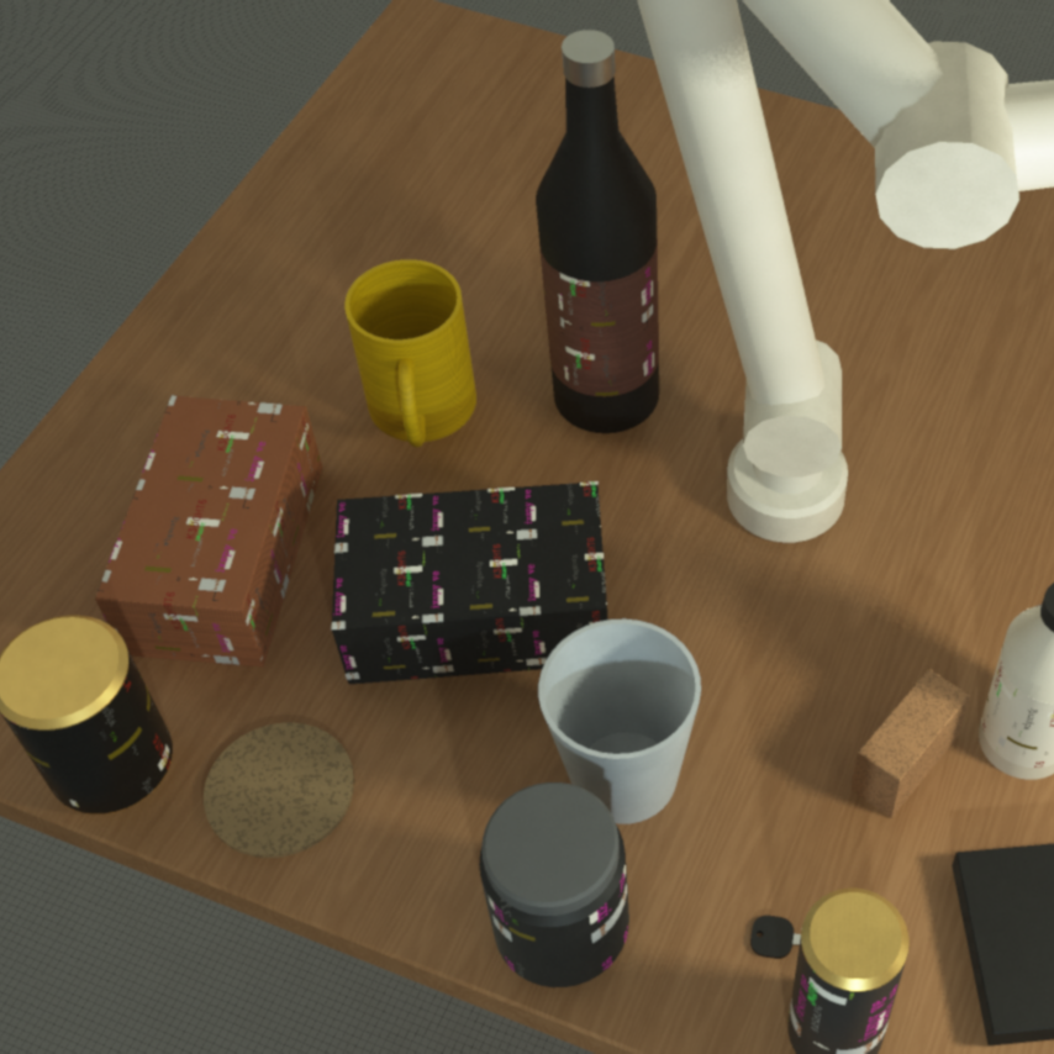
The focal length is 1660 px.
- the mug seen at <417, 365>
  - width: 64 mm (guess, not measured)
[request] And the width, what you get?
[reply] 74 mm
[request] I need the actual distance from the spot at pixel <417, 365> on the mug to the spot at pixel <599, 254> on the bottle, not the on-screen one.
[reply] 156 mm
